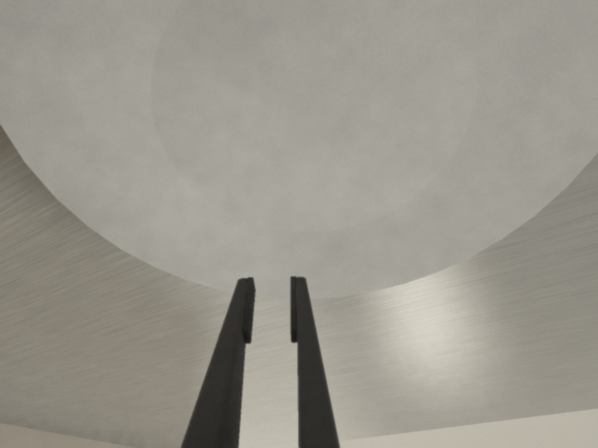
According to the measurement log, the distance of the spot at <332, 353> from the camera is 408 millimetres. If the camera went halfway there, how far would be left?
204 millimetres
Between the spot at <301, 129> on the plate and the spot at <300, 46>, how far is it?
40 millimetres
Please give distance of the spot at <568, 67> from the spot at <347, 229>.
136 millimetres
